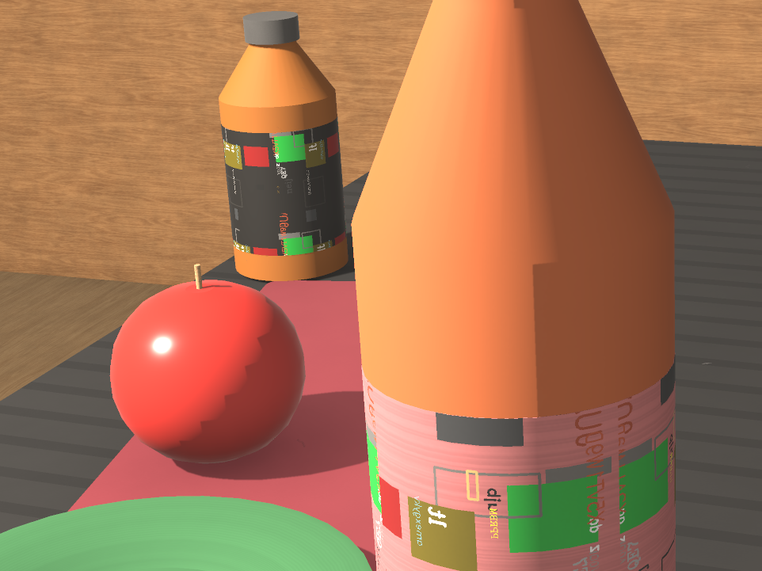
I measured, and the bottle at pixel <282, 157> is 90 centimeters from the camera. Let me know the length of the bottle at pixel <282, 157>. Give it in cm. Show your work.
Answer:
Depth ≈ 90.0 cm (from the question)
Edge pixels: (270, 11), (292, 279)
Size in pixels = √((292 - 270)² + (279 - 11)²) = 269 px
Focal length ≈ 1640 px
Actual size = depth · size in pixels / focal length = 90.0 · 269 / 1640 = 14.8 cm
